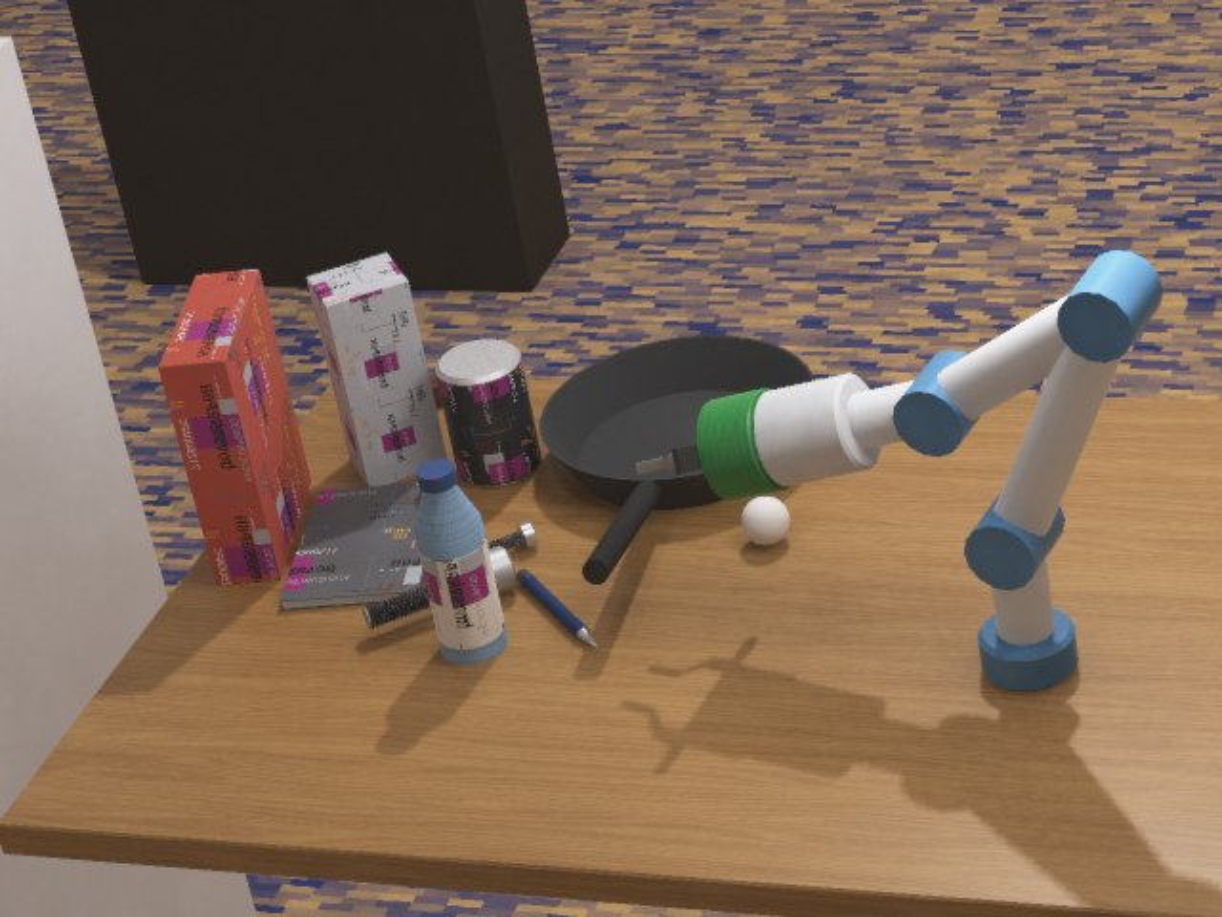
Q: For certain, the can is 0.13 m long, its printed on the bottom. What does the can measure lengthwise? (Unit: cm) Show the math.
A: Real size = 13.0 cm, as given
No estimate is needed, so the answer is 13.0 cm.
